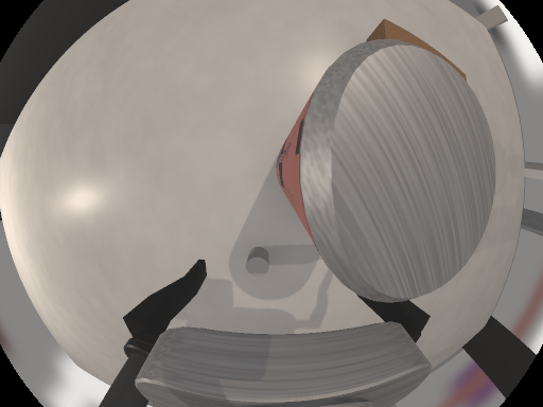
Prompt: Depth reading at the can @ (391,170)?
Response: 27 millimeters

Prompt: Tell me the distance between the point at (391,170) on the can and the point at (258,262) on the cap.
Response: 126 millimeters

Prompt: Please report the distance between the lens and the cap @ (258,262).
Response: 139 millimeters

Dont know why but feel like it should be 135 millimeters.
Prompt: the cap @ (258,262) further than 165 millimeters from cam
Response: no

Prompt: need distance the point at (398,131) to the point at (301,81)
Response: 140 millimeters

